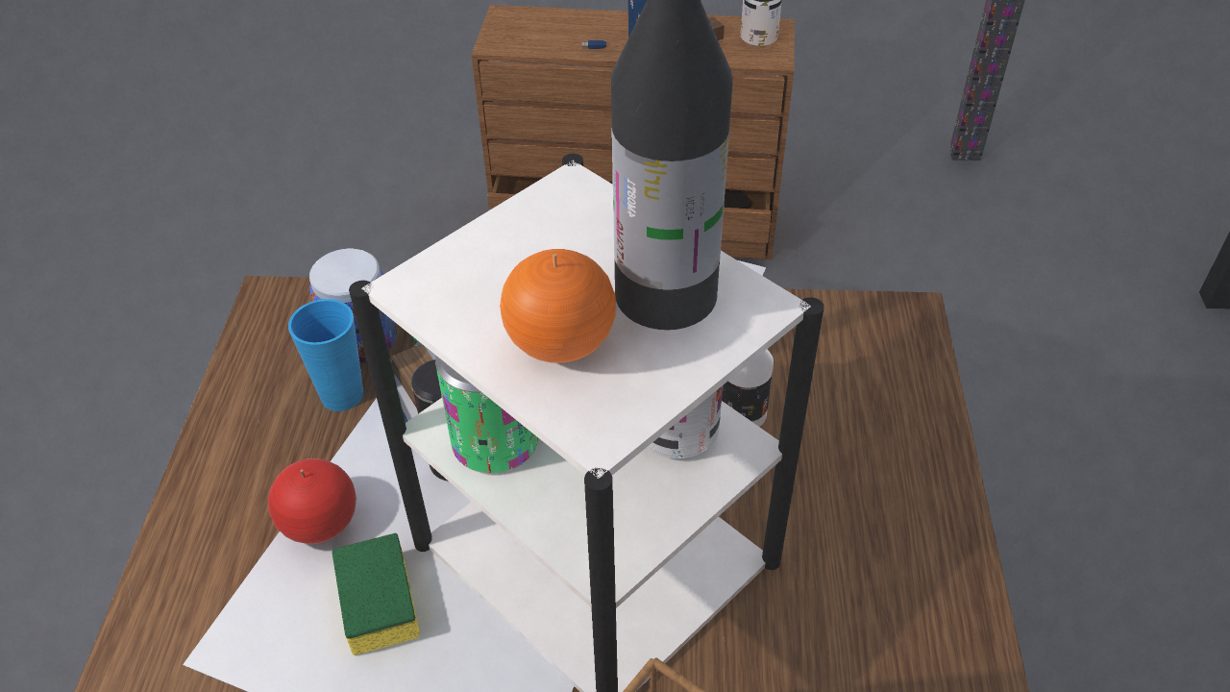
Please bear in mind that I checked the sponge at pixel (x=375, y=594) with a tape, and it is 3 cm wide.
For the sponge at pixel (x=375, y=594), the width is 3 cm.
